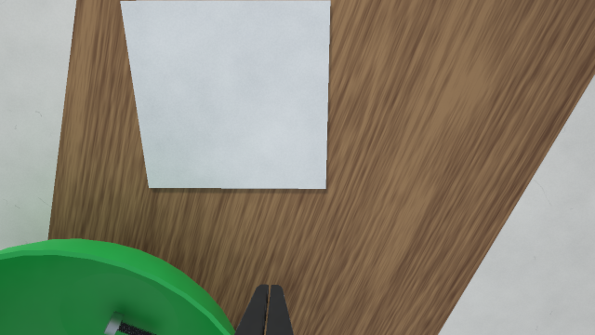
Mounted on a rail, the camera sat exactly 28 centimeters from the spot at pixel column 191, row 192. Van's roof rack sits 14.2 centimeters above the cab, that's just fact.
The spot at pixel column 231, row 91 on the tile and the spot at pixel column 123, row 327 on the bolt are 17.3 centimeters apart.
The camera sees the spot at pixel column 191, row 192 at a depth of 28 centimeters.
